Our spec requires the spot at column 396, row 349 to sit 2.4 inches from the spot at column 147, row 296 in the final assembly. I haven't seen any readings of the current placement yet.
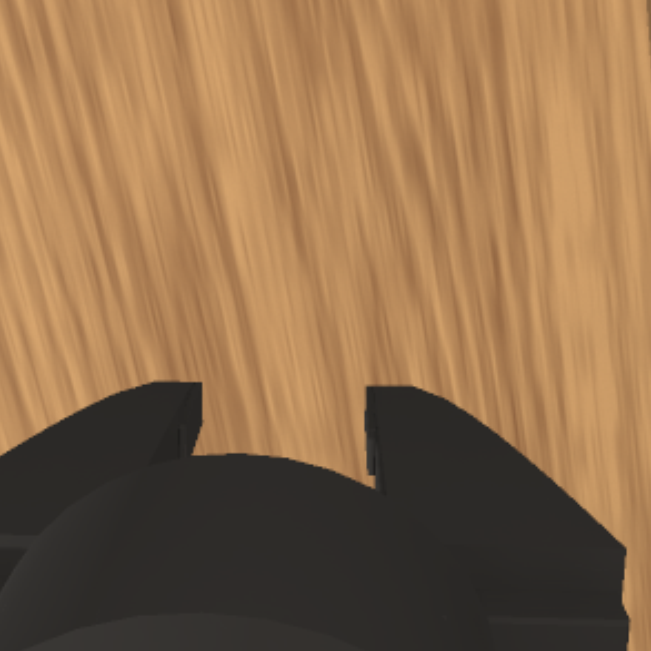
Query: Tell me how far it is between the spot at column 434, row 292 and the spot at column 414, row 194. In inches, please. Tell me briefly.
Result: Estimated: 1.1 inches.
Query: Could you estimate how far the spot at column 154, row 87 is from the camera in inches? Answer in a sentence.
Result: That's 8.4 inches.
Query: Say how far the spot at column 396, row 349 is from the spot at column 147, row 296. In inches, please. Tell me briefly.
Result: Somewhere around 2.6 inches.
